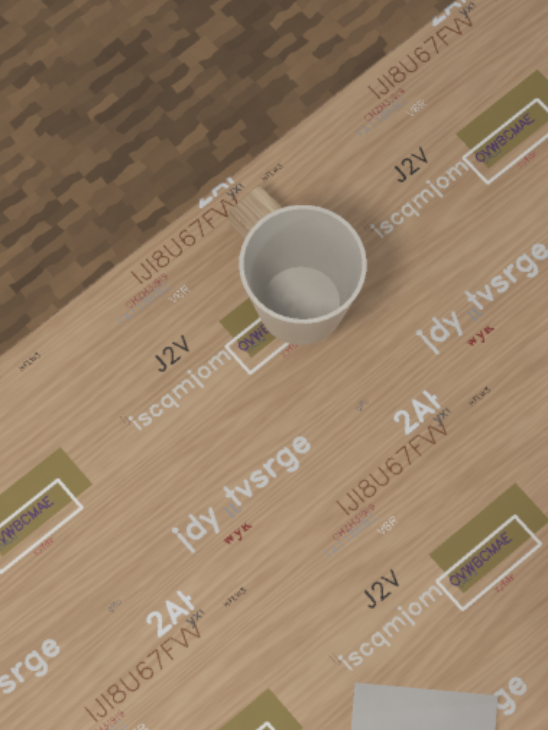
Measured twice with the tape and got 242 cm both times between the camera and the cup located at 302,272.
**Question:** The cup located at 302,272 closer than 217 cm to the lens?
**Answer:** no

